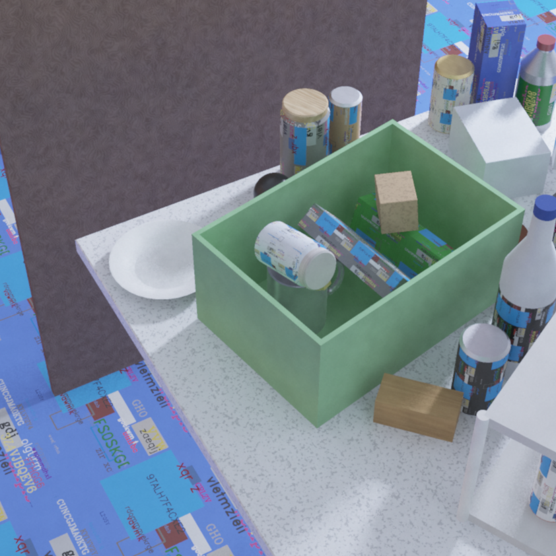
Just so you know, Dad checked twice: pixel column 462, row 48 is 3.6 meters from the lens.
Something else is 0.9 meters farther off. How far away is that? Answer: 4.5 meters
